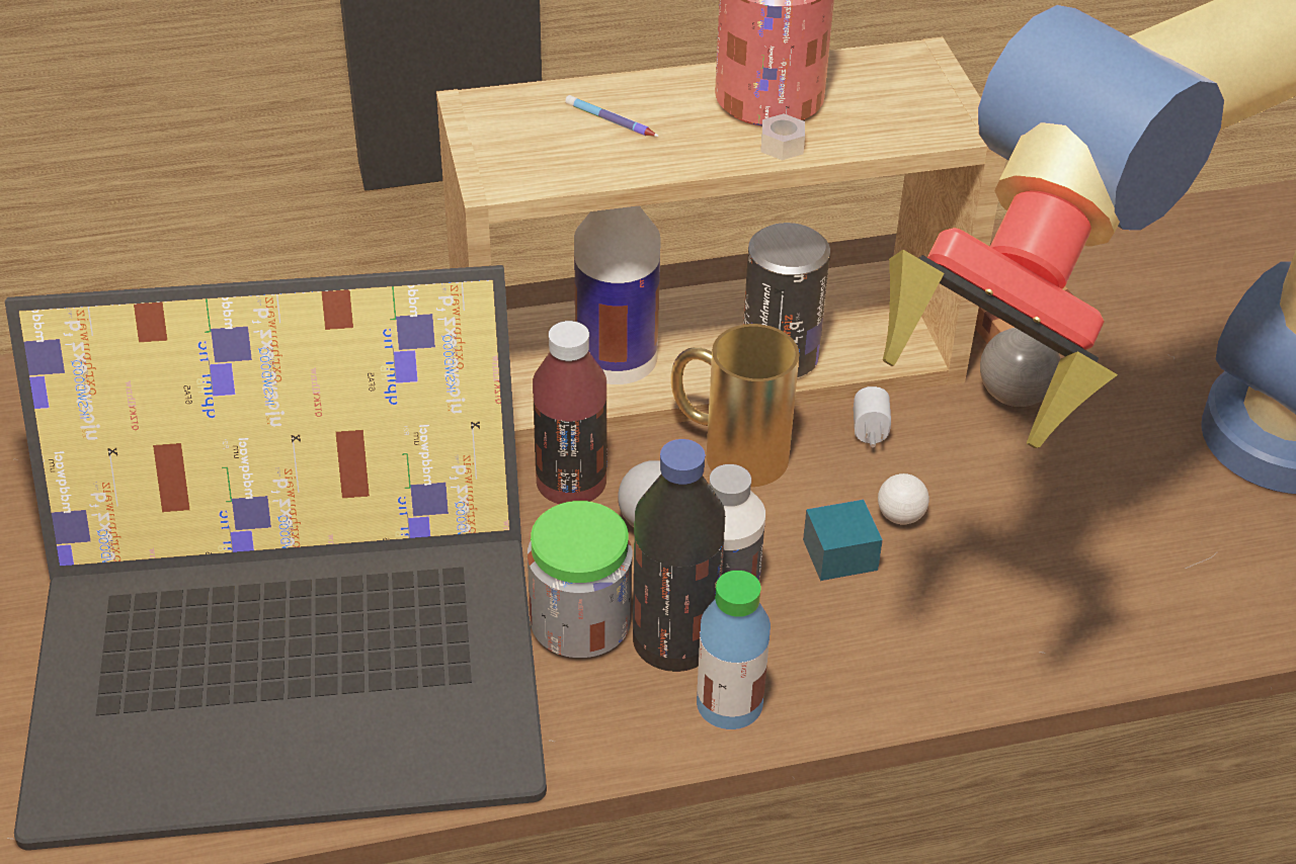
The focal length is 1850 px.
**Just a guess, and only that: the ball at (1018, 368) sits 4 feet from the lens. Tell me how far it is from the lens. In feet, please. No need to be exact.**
Maybe 5 feet.

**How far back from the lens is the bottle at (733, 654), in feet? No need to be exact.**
4 feet, roughly.

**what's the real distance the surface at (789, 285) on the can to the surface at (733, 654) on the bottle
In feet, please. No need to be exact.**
They're about 1 foot apart.

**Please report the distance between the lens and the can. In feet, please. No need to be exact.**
5 feet.

